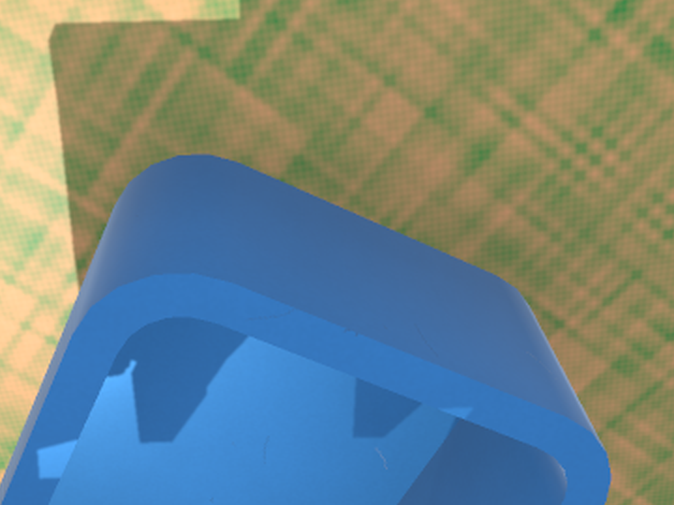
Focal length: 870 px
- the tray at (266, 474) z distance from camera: 16 centimeters
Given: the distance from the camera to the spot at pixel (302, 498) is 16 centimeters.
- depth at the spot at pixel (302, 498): 16 centimeters
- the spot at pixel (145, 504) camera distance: 16 centimeters
